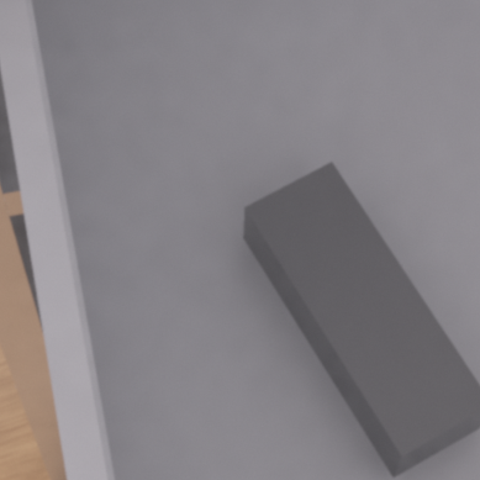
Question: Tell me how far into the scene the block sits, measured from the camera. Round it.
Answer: 0.43m

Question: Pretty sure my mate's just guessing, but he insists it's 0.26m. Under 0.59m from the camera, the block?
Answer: Yep

